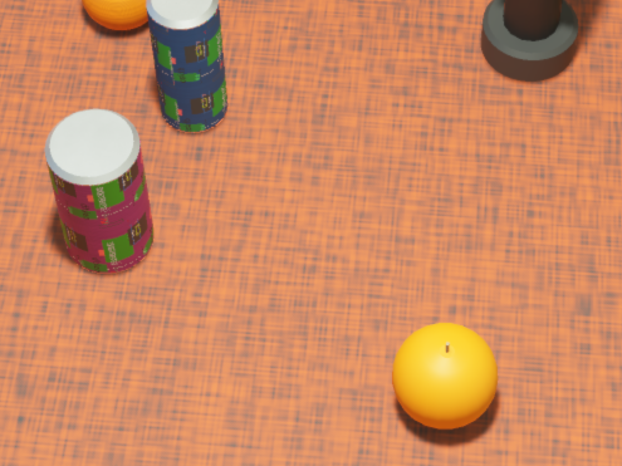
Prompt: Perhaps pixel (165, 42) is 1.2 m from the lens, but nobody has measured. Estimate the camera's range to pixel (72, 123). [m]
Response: Around 1.25 m

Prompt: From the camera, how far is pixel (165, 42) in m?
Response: Around 1.31 m

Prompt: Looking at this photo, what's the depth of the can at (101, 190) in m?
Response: Around 1.23 m

